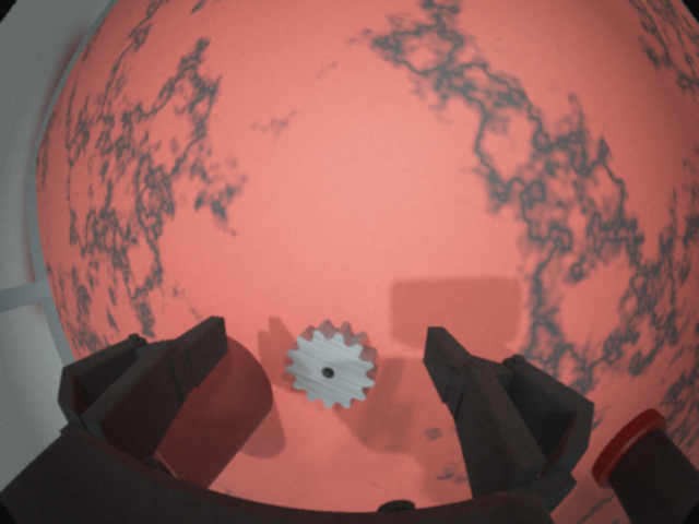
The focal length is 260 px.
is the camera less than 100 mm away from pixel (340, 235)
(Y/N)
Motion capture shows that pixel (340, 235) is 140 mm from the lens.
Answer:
N.
